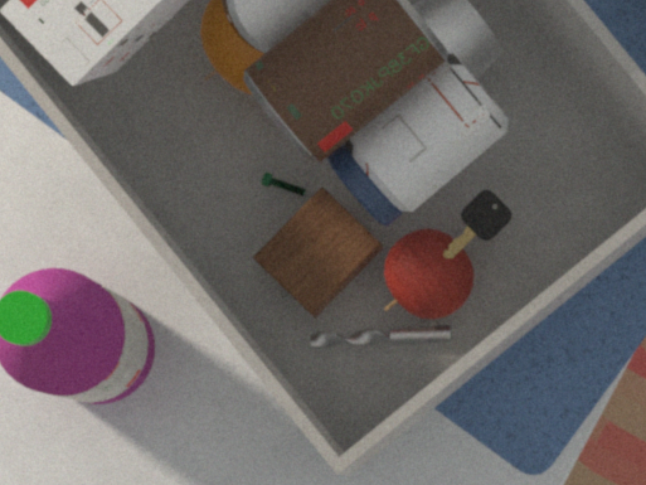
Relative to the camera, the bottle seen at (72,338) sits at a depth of 4.8 ft.
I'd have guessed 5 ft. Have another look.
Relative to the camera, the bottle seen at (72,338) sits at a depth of 4.8 ft.
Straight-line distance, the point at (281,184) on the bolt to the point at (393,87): 0.6 ft.
